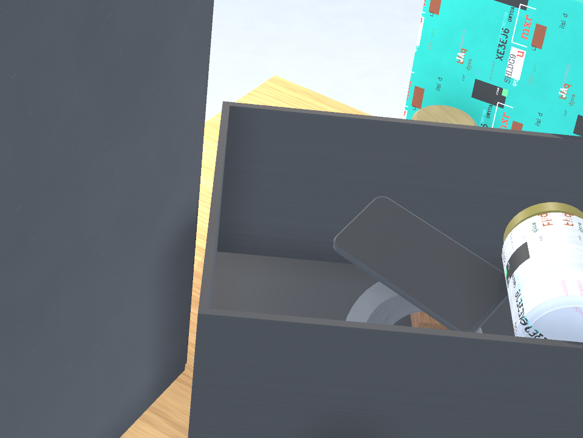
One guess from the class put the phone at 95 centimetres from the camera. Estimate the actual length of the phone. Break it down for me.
Distance from the camera: about 109.2 cm
Edge pixels: (354, 217), (493, 312)
Span in the image = sqrt((493 - 354)^2 + (312 - 217)^2) = 168 px
Focal length: about 1290 px
Physical span = distance from the camera * span in the image / focal length = 109.2 * 168 / 1290 = 14.2 cm
